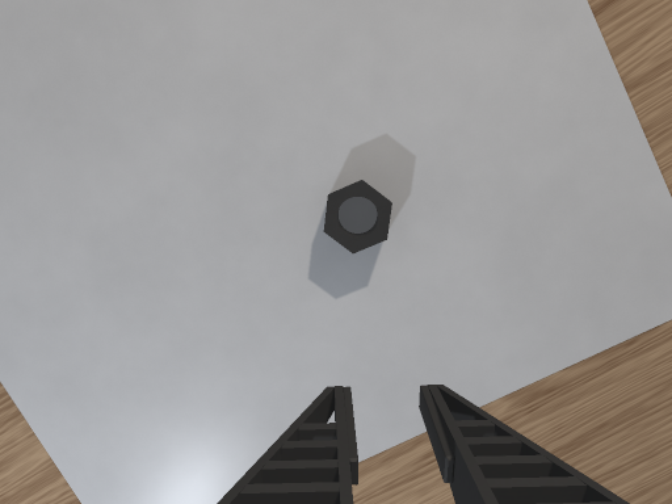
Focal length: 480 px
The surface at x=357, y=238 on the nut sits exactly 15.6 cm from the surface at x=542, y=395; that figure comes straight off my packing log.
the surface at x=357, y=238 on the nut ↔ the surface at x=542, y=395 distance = 15.6 cm.
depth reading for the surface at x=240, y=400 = 30.9 cm.
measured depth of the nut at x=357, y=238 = 26.8 cm.
